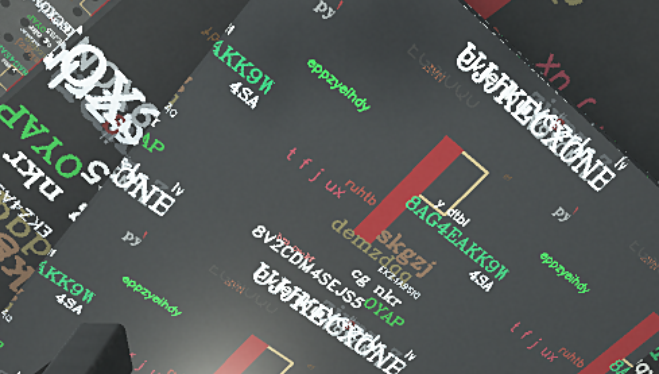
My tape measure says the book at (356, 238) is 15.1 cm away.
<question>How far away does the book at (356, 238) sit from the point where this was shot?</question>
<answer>15.1 cm.</answer>
